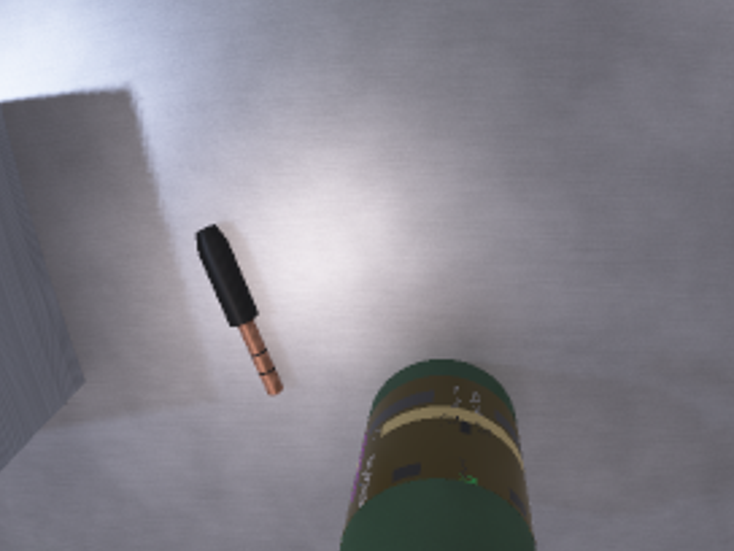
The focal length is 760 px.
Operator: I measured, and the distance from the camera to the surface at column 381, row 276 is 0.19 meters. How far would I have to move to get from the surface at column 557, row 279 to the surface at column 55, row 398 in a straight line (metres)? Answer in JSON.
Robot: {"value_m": 0.13}
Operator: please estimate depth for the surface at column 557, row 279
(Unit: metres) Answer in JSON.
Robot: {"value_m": 0.19}
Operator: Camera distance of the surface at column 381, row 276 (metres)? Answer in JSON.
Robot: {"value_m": 0.19}
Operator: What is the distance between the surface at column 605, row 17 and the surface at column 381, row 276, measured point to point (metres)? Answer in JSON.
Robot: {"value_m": 0.08}
